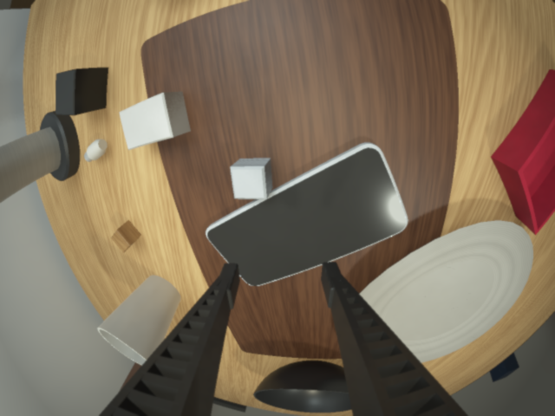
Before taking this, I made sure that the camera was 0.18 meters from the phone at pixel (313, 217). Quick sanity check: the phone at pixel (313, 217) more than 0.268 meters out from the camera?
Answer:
No
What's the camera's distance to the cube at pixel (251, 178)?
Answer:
Approx. 0.156 meters
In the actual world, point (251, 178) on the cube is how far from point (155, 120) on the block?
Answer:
Approx. 0.088 meters
